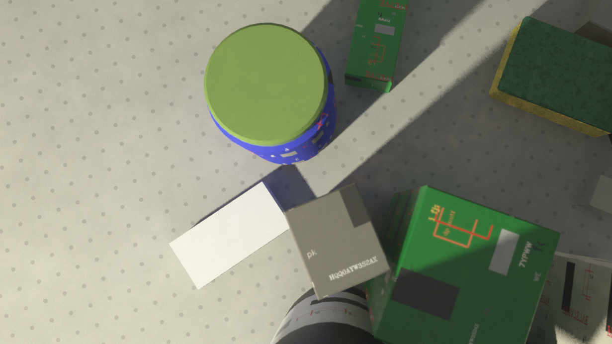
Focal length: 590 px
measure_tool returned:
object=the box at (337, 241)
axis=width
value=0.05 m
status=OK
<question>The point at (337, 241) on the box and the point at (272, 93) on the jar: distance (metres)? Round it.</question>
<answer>0.15 m</answer>
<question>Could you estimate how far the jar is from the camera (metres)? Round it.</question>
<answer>0.47 m from the camera.</answer>
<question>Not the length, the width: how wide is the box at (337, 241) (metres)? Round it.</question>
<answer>You said it's 0.05 m.</answer>
